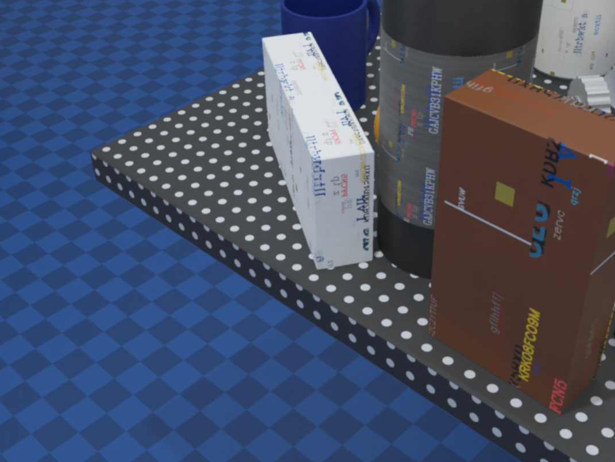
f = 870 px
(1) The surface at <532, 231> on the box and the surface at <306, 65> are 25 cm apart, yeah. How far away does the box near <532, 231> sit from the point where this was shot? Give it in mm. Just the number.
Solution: 425
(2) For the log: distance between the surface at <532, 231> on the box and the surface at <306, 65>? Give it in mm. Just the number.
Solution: 250
